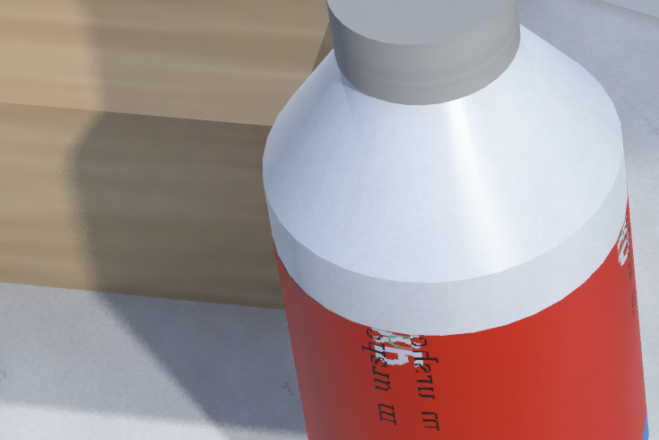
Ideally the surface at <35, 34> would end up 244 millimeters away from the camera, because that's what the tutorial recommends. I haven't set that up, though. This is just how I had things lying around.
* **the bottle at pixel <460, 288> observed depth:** 644 millimeters.
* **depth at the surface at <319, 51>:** 741 millimeters.
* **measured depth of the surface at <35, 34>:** 752 millimeters.
